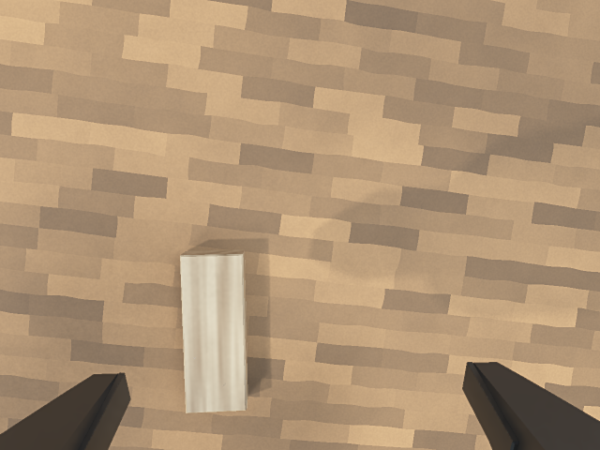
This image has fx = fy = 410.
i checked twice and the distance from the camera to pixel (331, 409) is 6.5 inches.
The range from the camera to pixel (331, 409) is 6.5 inches.
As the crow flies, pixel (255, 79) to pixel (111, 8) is 2.2 inches.
